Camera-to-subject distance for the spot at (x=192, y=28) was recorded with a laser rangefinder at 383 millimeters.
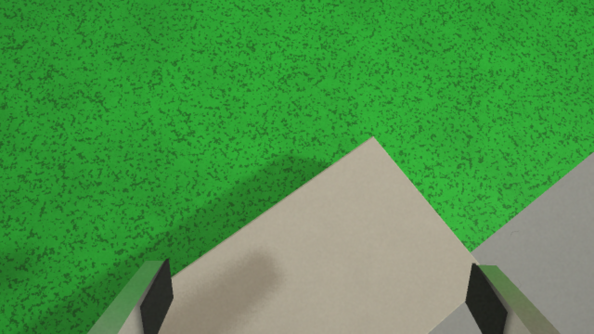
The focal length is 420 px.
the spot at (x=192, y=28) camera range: 383 millimeters
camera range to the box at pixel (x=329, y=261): 252 millimeters
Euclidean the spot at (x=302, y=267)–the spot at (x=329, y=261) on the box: 17 millimeters
